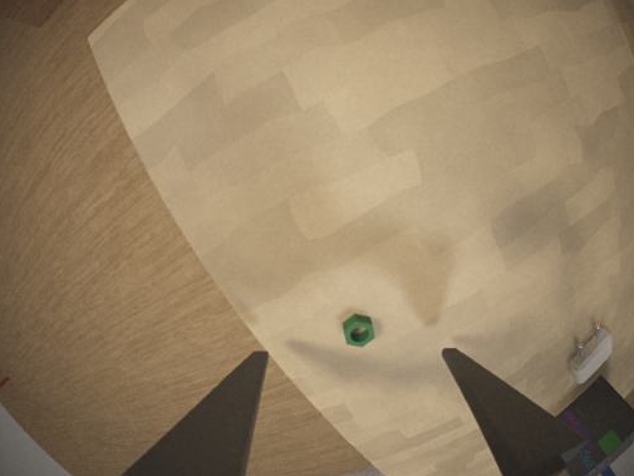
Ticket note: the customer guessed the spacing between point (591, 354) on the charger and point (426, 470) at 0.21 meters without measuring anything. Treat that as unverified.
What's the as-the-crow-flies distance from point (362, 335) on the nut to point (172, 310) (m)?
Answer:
Around 0.959 meters
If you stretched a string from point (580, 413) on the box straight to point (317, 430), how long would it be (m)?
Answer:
Around 1.185 meters
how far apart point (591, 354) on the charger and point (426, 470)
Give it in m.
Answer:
Around 0.158 meters
